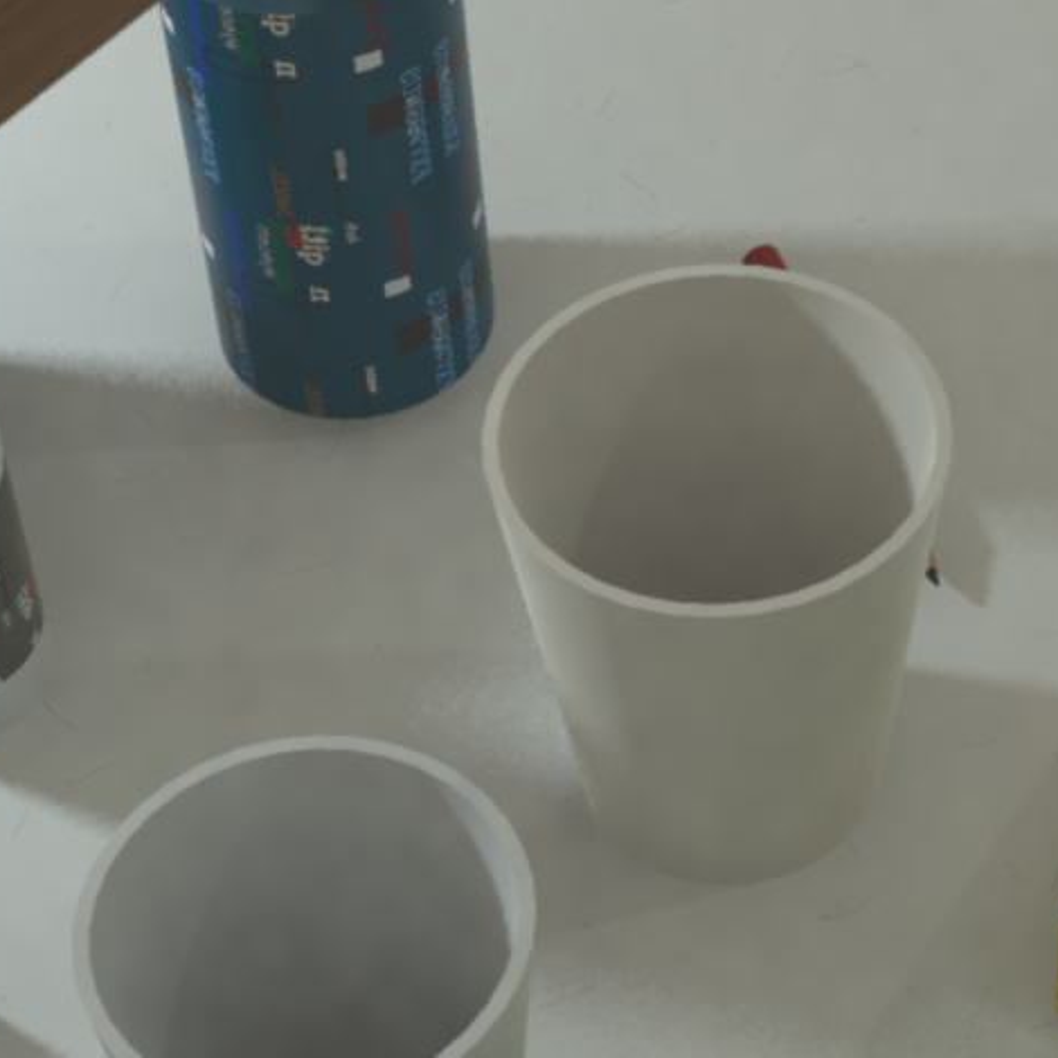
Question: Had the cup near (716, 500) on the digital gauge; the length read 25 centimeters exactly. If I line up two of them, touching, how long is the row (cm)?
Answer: That would be 50 centimeters.

